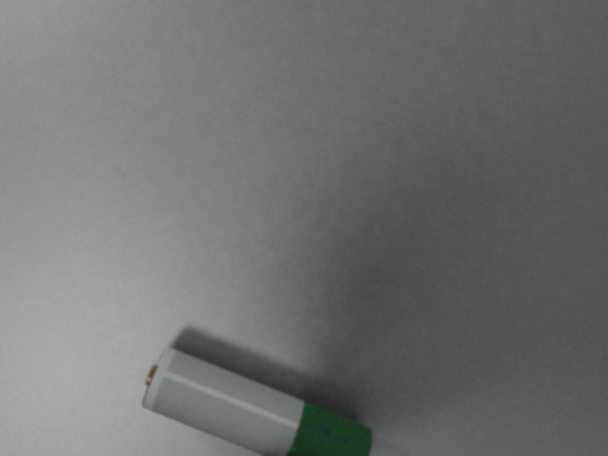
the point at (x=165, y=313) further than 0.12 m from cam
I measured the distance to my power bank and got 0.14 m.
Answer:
yes
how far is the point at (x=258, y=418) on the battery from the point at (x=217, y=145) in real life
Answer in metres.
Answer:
About 0.06 m apart.
